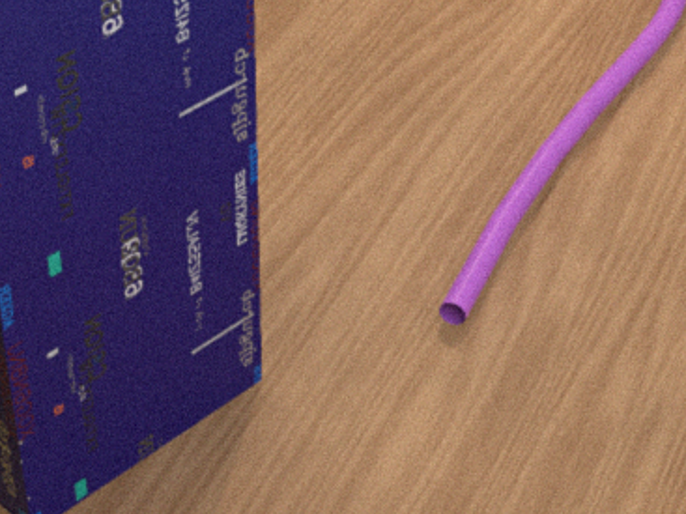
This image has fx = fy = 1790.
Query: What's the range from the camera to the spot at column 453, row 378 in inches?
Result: 16.5
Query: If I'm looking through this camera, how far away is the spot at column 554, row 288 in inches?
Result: 17.5
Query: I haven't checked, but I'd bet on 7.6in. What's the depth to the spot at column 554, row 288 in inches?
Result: 17.5
